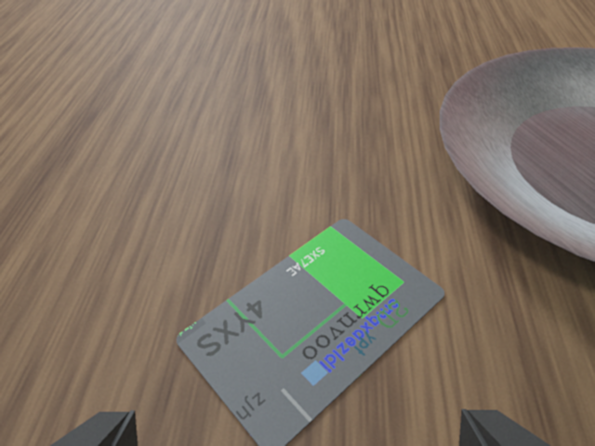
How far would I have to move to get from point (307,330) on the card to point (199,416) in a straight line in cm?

About 4.5cm, straight-line.

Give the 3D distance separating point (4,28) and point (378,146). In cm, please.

I get 30.1cm.

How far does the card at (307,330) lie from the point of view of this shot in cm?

Its depth is about 16.7cm.

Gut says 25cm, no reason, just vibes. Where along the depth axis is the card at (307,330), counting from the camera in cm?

I'd say 16.7cm.

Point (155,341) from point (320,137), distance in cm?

I'd say 13.1cm.

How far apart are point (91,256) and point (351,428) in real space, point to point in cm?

Roughly 12.4cm in a straight line.

